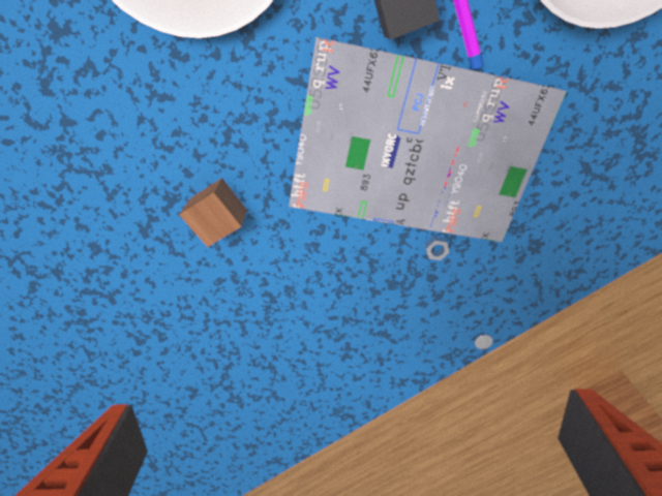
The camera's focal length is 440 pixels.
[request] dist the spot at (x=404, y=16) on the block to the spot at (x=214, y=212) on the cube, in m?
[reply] ~0.2 metres
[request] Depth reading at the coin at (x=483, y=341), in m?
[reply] ~0.47 metres
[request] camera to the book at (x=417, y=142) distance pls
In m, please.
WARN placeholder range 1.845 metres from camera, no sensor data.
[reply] ~0.356 metres
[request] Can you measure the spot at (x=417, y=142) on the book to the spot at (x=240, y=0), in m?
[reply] ~0.167 metres
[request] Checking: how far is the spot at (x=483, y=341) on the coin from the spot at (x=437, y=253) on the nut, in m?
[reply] ~0.128 metres
